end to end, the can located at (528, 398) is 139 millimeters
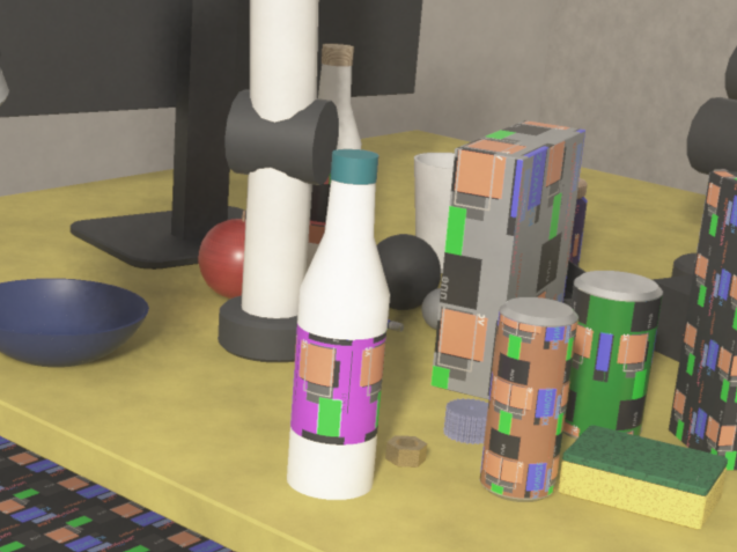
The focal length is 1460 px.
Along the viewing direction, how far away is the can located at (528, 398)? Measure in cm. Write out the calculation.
True size = 13.9 cm (your figure)
Endpoints: (515, 501), (540, 299)
Size in pixels = √((540 − 515)² + (501 − 299)²) = 204 px
Distance = focal length × true size / size in pixels = 1460 × 13.9 / 204 = 99.5 cm
